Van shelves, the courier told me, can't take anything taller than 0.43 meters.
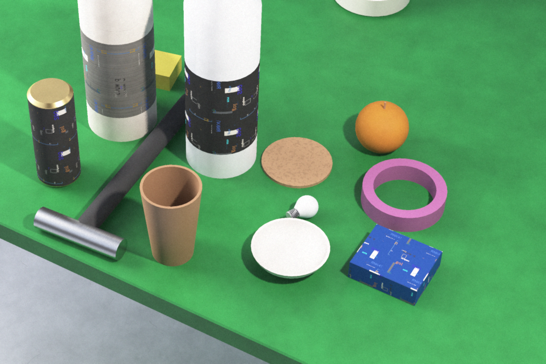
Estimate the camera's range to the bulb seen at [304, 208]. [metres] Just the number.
1.51
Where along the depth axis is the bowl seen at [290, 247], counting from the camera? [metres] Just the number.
1.48
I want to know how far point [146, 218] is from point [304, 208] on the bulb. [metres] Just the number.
0.2
